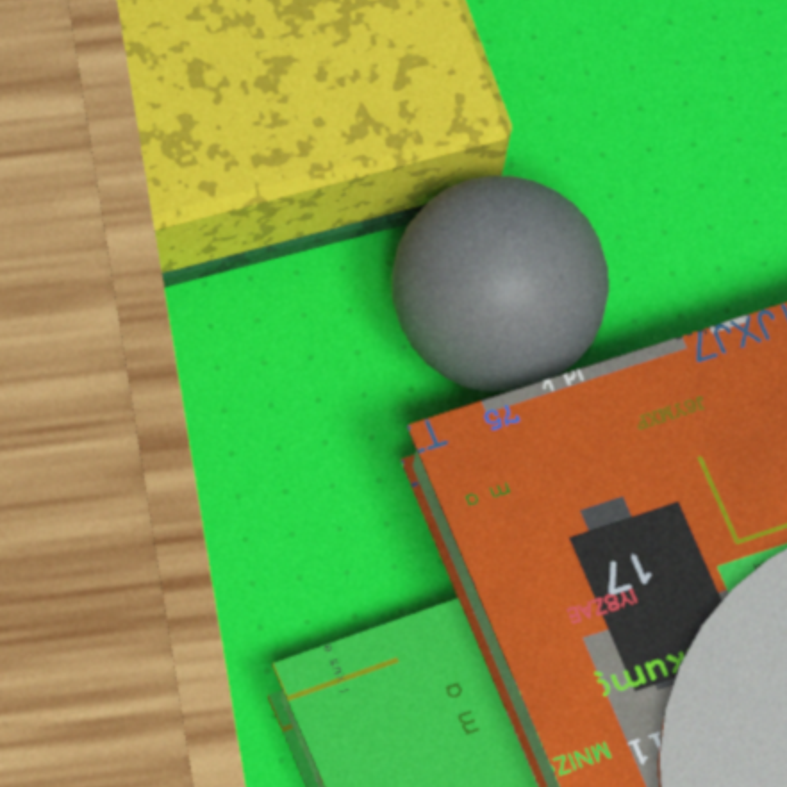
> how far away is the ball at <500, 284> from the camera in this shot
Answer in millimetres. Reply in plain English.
Roughly 1159 mm.
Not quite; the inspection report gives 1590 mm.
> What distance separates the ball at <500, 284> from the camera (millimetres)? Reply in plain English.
1590 mm from the camera.
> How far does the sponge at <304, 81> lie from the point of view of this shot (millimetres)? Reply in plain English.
Depth: 1624 mm.
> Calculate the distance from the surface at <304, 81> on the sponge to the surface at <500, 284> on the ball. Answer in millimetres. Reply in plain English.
It comes to 79 mm.
